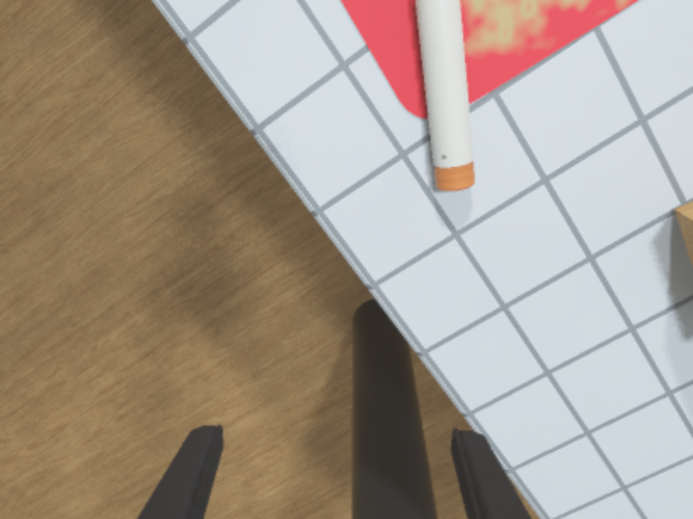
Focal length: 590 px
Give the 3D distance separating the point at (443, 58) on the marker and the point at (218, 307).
854 mm
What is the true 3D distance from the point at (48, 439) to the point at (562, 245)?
1152 mm
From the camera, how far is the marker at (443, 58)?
199 mm
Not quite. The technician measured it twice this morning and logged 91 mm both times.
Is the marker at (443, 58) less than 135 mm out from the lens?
yes
